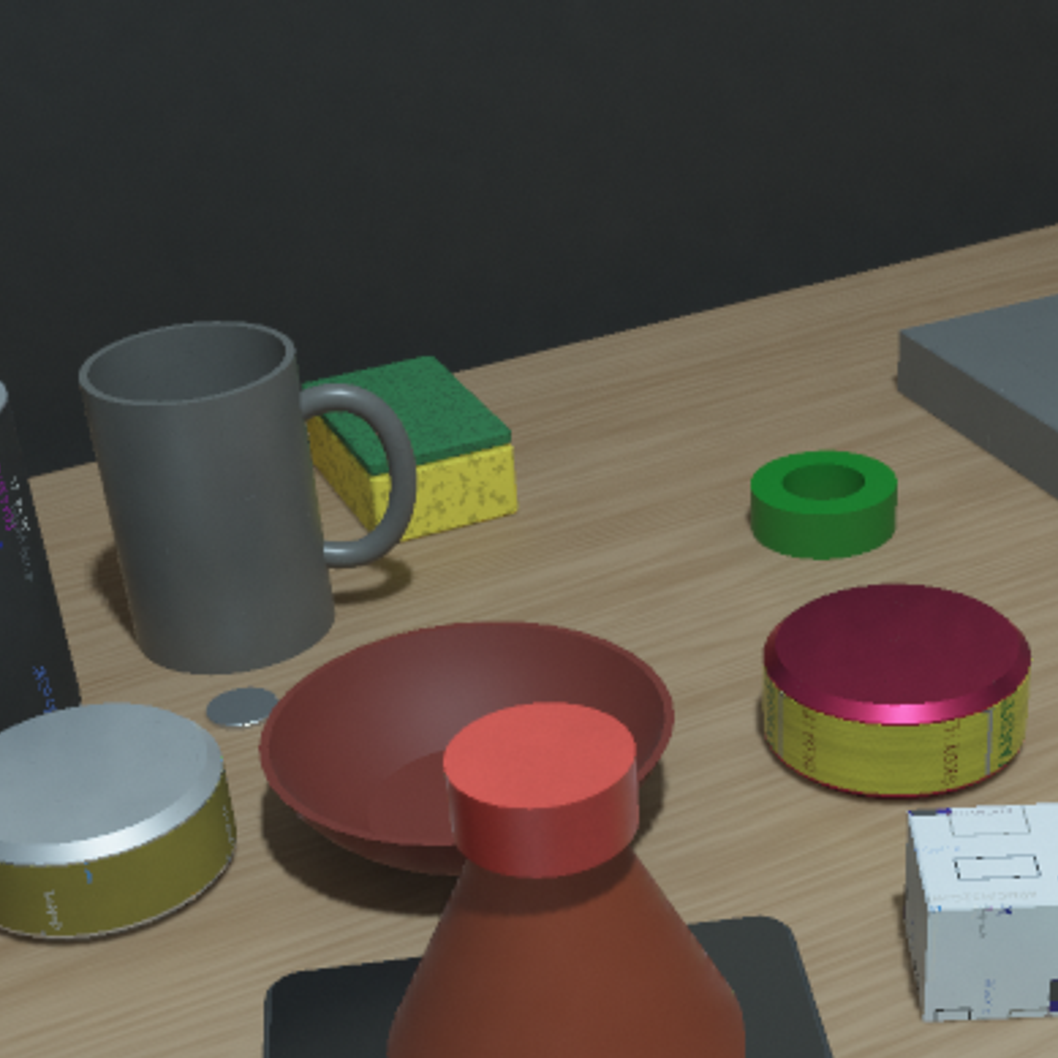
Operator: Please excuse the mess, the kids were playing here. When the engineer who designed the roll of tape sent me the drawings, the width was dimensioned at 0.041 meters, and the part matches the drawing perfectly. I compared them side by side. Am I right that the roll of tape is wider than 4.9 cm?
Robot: no
